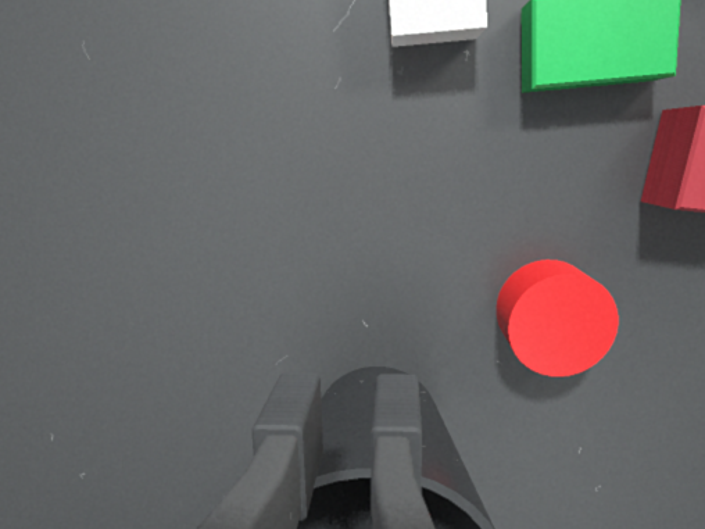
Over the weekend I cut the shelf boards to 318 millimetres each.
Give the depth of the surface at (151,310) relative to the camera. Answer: Roughly 229 millimetres
